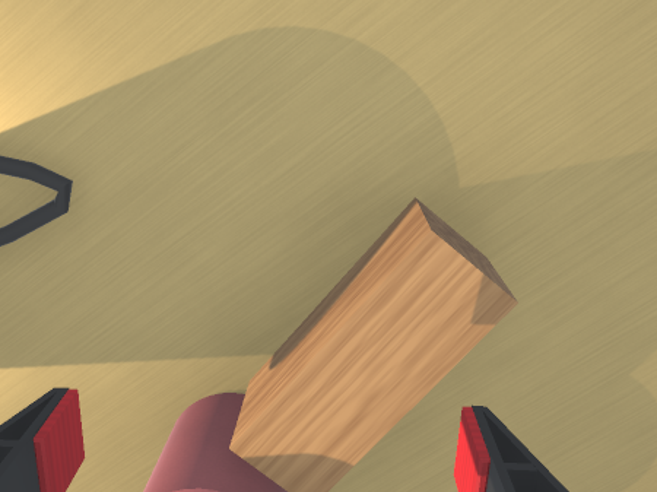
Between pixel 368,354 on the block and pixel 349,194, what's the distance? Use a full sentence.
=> Pixel 368,354 on the block and pixel 349,194 are 5.1 centimeters apart.
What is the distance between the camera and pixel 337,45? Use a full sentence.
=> The distance between the lens and pixel 337,45 is 17.6 centimeters.
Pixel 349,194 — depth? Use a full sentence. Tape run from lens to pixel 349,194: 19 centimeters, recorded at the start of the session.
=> The depth of pixel 349,194 is 19 centimeters.
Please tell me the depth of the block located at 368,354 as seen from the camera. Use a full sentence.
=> The block located at 368,354 is at a depth of 16.4 centimeters.
